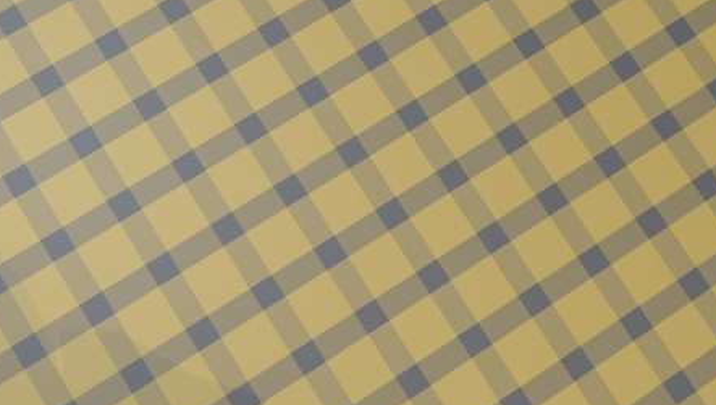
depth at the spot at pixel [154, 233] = 0.147 m
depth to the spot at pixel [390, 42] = 0.163 m
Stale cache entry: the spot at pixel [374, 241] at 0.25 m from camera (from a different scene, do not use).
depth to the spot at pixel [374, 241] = 0.155 m
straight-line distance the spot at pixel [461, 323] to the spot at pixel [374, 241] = 0.024 m
